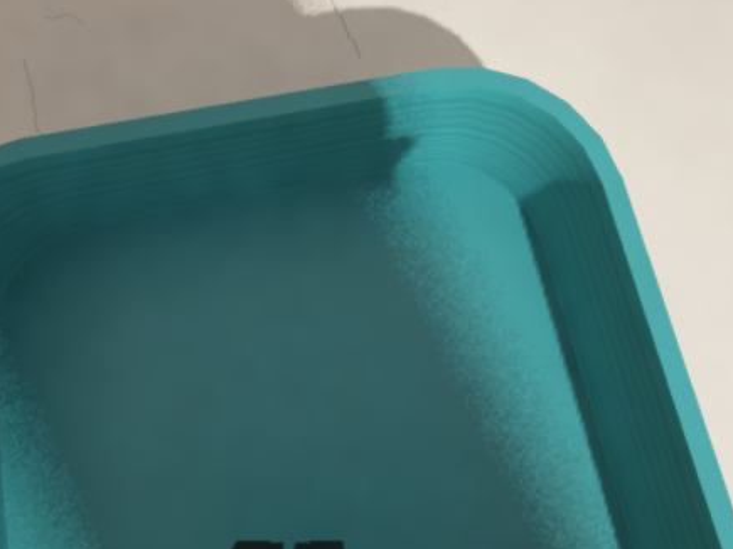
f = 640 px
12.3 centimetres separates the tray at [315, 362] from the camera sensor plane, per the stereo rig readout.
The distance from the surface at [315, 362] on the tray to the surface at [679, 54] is 10.9 centimetres.
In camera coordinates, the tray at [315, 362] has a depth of 12.3 centimetres.
